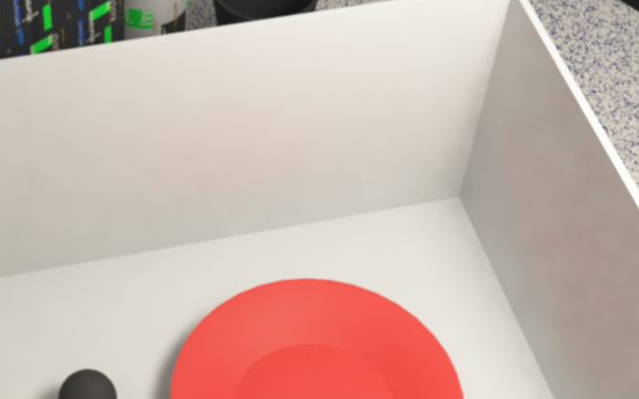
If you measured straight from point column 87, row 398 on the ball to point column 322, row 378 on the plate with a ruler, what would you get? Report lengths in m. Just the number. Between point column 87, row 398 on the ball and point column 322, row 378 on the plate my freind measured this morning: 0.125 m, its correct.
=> 0.125
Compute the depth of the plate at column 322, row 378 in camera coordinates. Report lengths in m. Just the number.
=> 0.734
